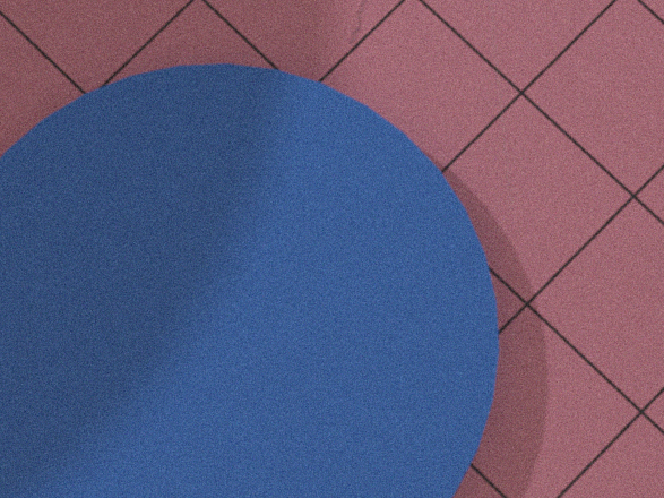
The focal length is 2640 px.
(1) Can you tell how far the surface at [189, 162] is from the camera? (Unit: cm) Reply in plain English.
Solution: The surface at [189, 162] is at a depth of 45 cm.
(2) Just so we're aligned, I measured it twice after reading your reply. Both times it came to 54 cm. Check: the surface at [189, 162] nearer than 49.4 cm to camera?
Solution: no
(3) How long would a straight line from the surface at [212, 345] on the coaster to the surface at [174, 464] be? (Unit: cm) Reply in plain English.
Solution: The segment joining the surface at [212, 345] on the coaster and the surface at [174, 464] has a length of 2.5 cm.
